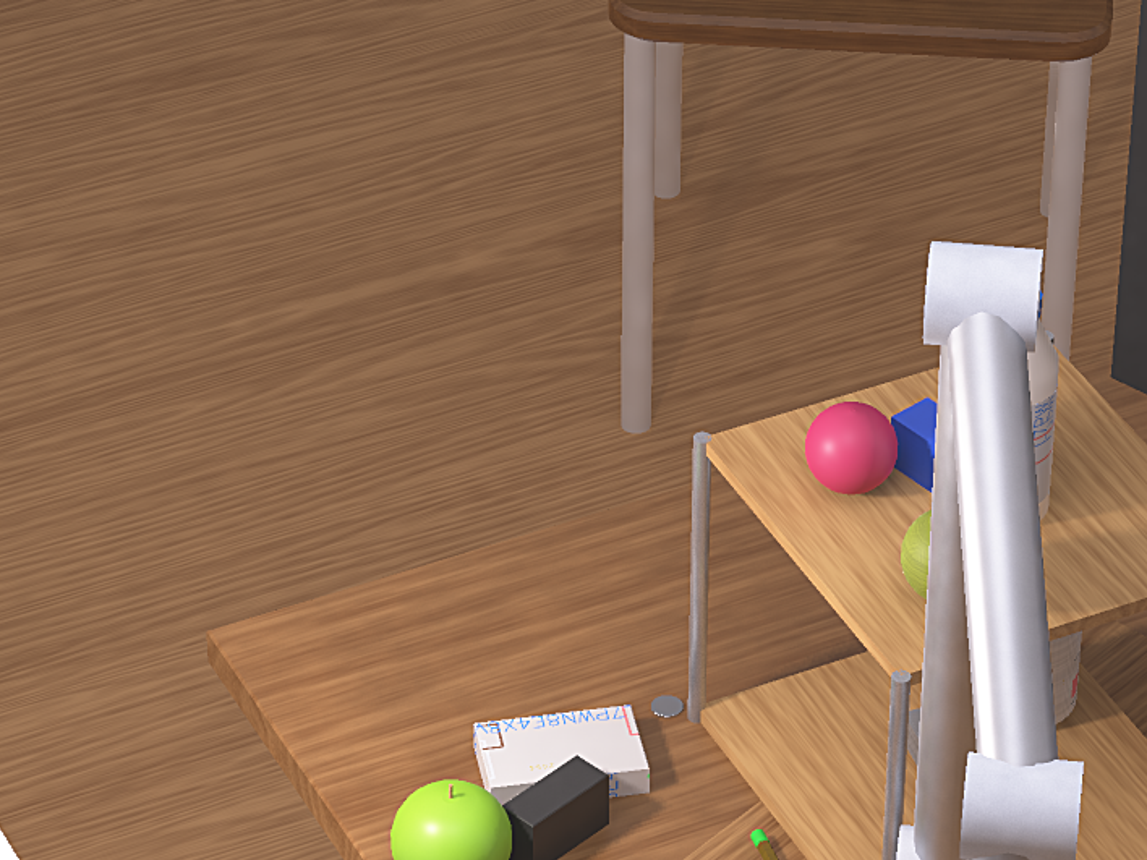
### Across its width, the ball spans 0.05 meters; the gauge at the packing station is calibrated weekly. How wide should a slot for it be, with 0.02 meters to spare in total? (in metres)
0.07

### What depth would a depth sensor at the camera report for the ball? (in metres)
2.91

